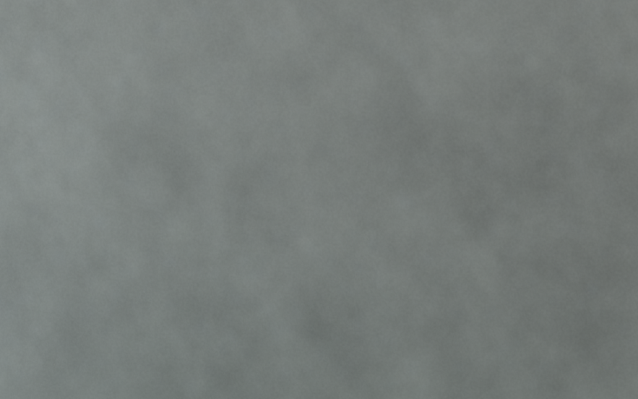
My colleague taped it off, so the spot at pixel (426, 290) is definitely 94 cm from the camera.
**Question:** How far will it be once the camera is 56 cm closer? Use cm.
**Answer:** 38

